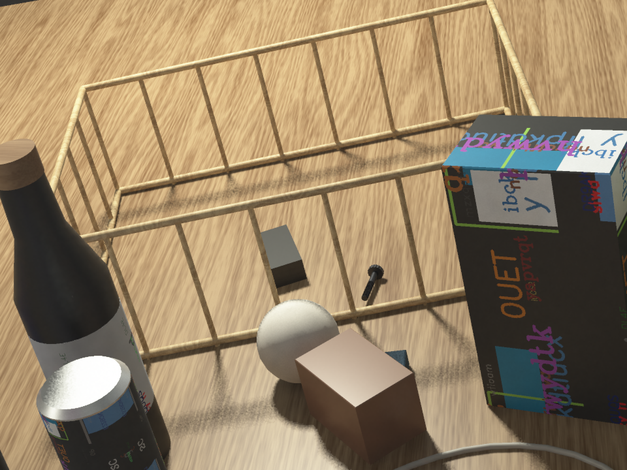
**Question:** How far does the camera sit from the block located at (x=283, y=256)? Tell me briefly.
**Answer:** About 979 millimetres.

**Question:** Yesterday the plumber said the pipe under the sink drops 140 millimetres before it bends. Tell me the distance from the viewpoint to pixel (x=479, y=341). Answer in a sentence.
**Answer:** Its depth is about 779 millimetres.

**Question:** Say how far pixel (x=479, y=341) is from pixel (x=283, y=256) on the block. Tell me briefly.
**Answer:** Around 241 millimetres, point to point.

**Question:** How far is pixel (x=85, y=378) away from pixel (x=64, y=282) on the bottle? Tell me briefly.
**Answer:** About 79 millimetres.

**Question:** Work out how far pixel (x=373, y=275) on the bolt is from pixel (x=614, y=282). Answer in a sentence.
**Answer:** It comes to 268 millimetres.

